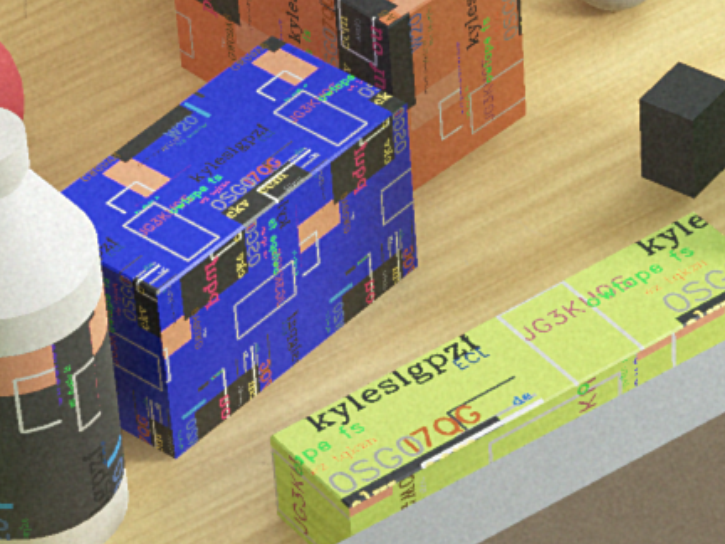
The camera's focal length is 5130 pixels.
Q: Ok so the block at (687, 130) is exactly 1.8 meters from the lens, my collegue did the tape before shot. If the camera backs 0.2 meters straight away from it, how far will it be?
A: 2 meters
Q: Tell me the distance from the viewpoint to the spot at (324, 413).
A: 1.69 meters
